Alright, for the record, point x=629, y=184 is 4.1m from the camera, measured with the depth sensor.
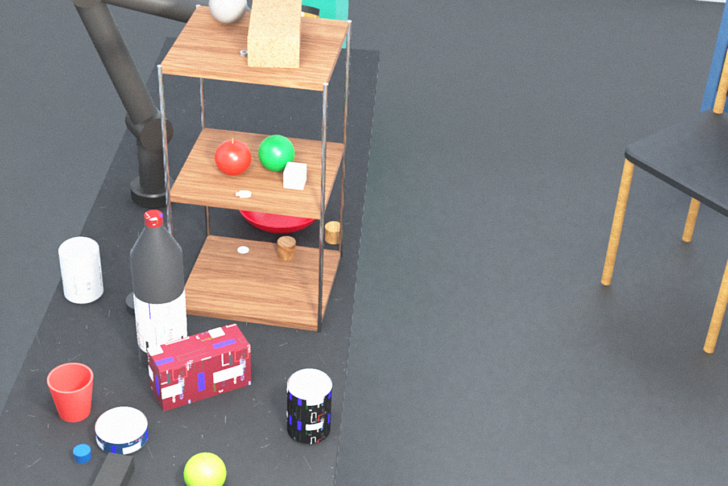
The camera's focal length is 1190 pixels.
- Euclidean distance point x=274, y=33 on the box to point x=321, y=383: 0.71m
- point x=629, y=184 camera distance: 4.1m
